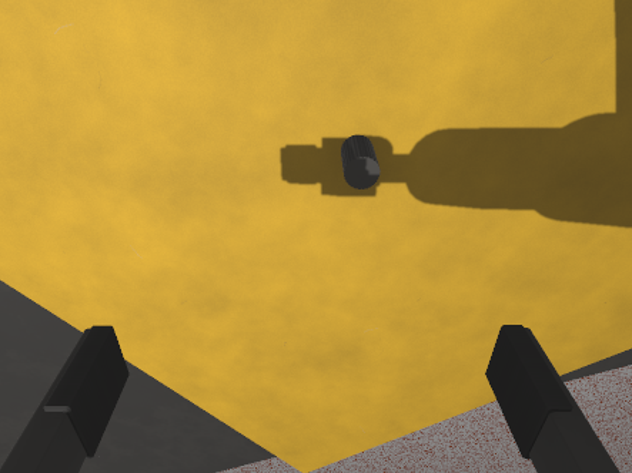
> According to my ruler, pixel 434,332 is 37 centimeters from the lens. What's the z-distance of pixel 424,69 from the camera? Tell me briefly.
The depth is 24.4 centimeters.
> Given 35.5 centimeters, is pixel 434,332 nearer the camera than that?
nope
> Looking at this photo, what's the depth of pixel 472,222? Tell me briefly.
That's 30.5 centimeters.
